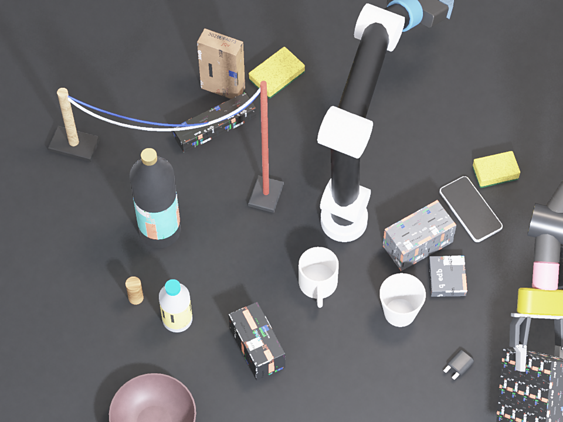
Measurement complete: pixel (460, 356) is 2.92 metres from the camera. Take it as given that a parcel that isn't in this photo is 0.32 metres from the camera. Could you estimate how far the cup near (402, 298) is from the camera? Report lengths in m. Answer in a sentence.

In camera coordinates, the cup near (402, 298) has a depth of 2.99 metres.

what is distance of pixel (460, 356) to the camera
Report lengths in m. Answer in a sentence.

The z-distance from the camera to pixel (460, 356) is 2.92 metres.

